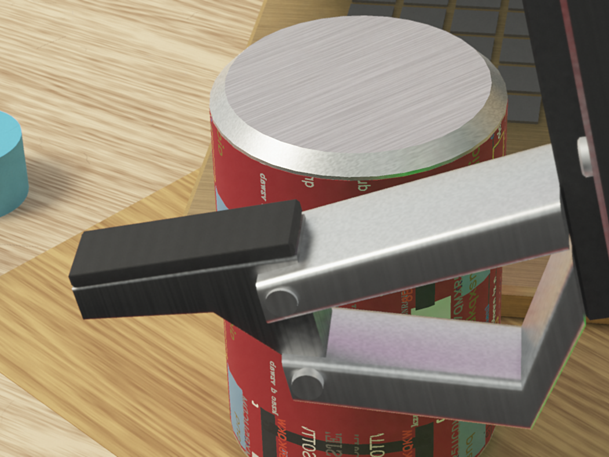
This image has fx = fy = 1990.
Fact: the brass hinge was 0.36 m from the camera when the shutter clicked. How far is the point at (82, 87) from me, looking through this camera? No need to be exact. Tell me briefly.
Close to 0.71 m.
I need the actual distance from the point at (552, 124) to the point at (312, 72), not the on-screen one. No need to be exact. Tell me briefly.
Roughly 0.24 m in a straight line.
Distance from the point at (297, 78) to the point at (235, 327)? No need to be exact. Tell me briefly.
They're about 0.07 m apart.
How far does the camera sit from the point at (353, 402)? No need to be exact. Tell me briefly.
0.29 m or so.
